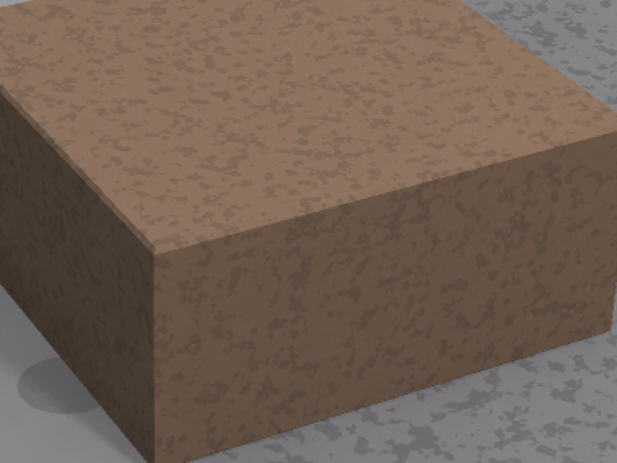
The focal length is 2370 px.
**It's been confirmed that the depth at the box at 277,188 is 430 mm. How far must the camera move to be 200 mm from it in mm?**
230 mm.

